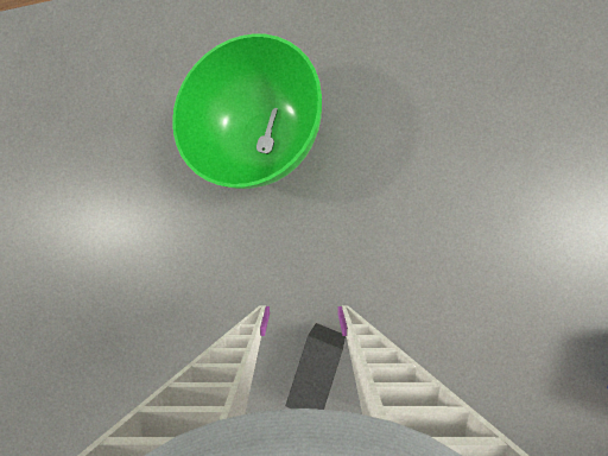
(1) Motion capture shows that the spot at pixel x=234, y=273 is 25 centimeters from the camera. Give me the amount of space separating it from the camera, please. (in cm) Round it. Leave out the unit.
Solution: 25
